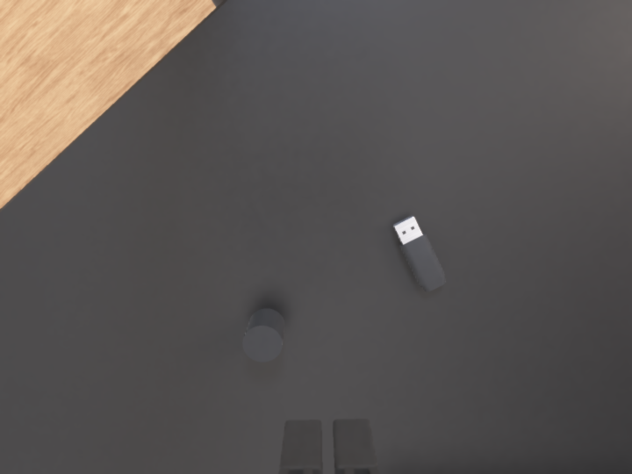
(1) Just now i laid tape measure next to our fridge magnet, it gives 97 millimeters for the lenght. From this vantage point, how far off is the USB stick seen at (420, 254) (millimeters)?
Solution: 219
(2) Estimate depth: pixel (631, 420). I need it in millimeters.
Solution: 254
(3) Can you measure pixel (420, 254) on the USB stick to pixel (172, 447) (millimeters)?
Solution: 198
